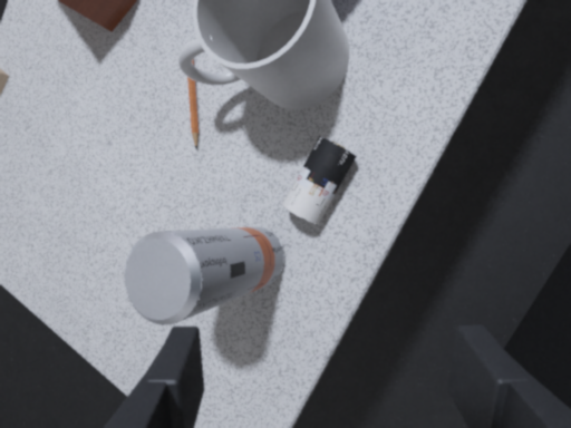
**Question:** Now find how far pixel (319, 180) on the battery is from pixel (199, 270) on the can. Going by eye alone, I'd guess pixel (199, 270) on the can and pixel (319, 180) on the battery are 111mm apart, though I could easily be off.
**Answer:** 120mm

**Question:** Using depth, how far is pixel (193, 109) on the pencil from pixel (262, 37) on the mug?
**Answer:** 90mm

